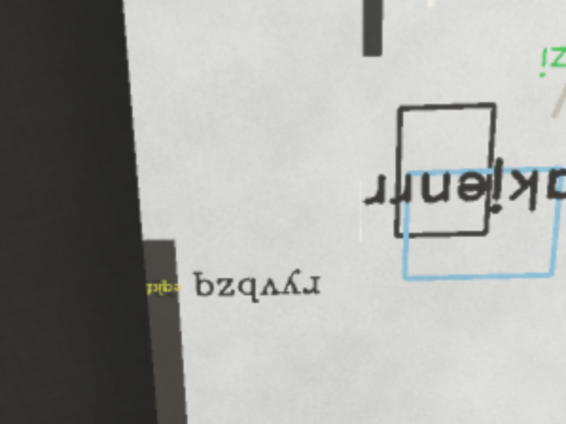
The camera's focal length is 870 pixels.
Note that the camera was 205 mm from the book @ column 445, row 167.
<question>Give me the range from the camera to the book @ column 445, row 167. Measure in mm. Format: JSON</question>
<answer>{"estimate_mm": 205}</answer>
